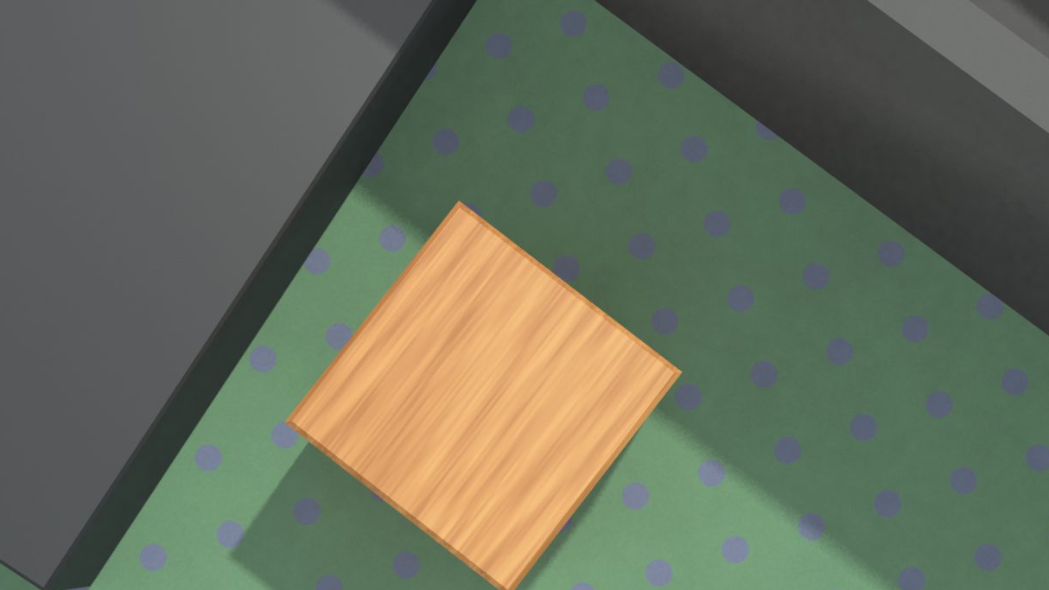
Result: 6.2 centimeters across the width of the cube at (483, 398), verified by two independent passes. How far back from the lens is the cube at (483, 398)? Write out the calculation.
True span ≈ 6.2 cm (your figure)
Opposite edges: (372, 311), (595, 484)
Apparent span = √((595 − 372)² + (484 − 311)²) = 282 px
Focal length ≈ 2030 px
Depth = focal length × true span / apparent span = 2030 × 6.2 / 282 = 44.6 cm
